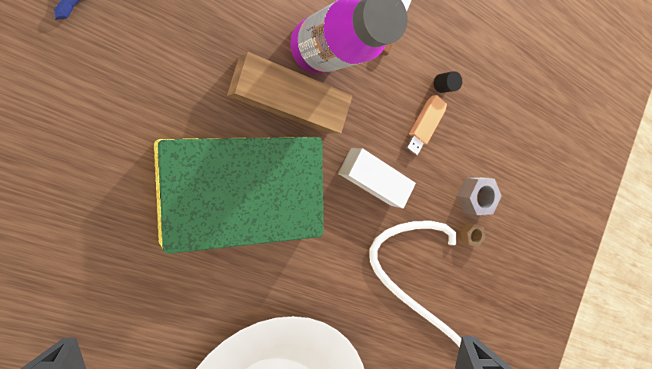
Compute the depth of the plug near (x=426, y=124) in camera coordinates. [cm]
41.1 centimeters
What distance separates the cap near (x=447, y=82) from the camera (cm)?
40.5 centimeters
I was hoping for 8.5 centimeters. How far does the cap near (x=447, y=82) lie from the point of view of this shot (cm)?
40.5 centimeters
